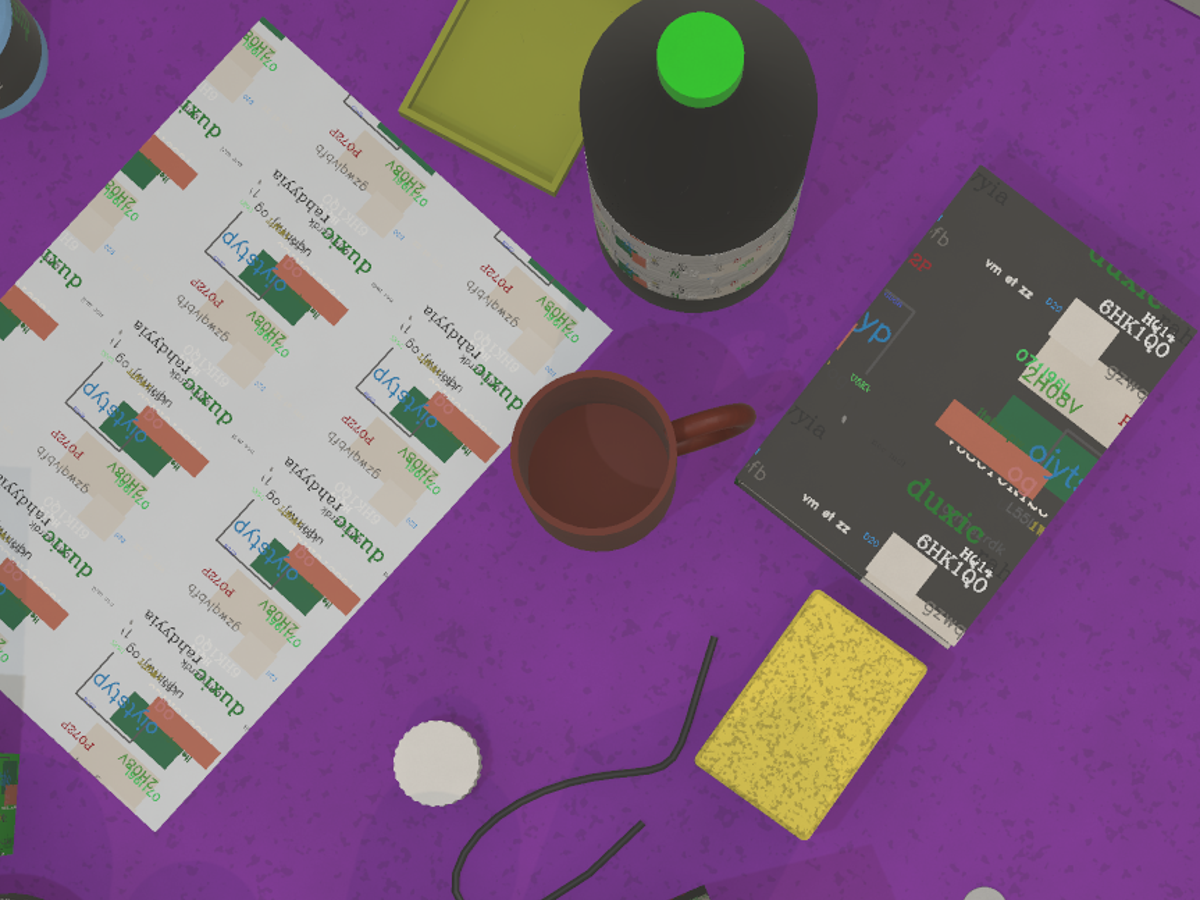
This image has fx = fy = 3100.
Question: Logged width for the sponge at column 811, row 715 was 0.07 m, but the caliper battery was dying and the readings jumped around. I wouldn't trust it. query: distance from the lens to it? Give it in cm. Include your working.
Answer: Actual size ≈ 5.9 cm
Opposite edges: (753, 674), (866, 754)
Size in the image = √((866 - 753)² + (754 - 674)²) = 138 px
Depth = focal length × actual size / size in the image = 3100 × 5.9 / 138 = 132.5 cm
